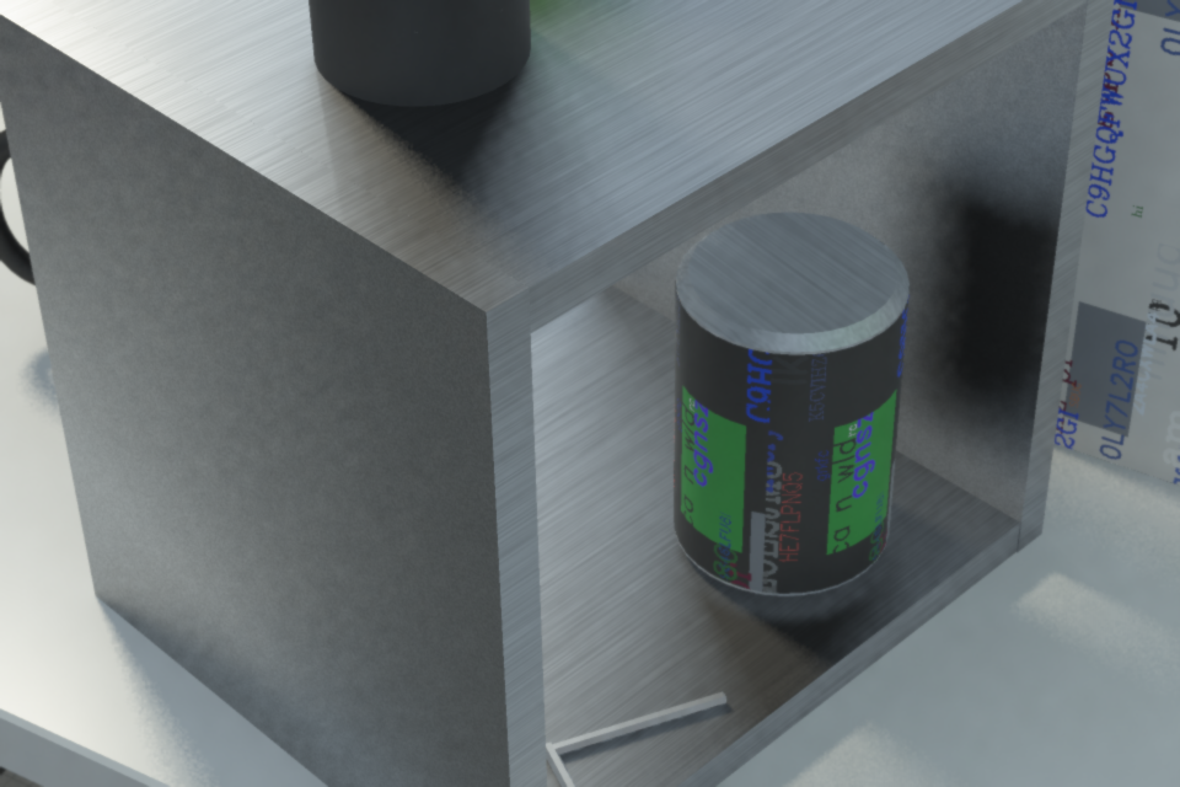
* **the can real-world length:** 13 centimetres.
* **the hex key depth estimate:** 77 centimetres.
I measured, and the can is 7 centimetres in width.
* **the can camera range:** 74 centimetres.
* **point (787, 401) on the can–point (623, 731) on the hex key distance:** 11 centimetres.
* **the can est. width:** 7 centimetres.
